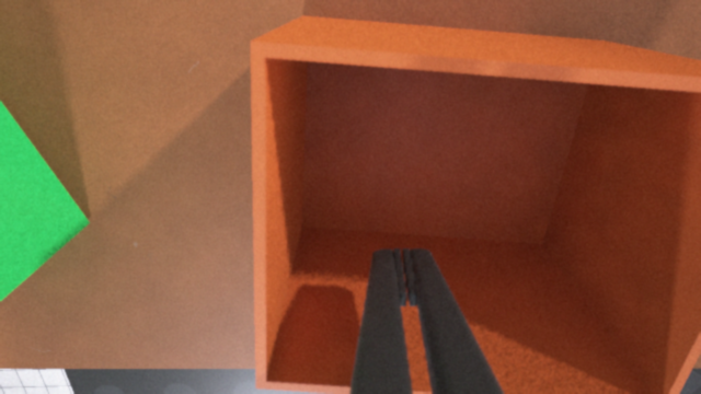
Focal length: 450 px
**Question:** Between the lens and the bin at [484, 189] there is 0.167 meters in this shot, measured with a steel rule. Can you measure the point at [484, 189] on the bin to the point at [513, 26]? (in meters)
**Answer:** 0.056 meters

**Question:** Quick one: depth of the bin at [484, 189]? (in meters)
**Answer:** 0.167 meters

